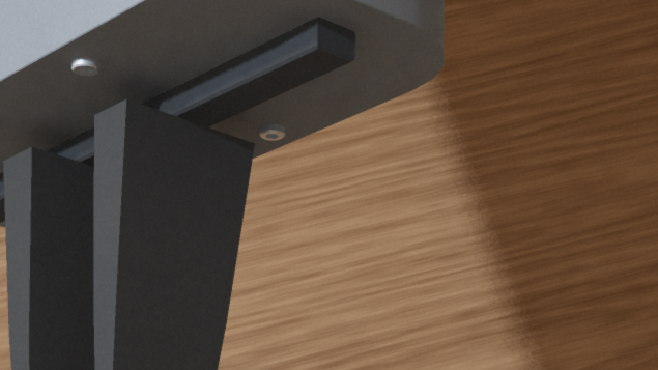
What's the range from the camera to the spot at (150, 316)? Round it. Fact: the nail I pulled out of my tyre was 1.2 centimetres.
32 centimetres
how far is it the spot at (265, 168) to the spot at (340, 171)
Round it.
6 centimetres
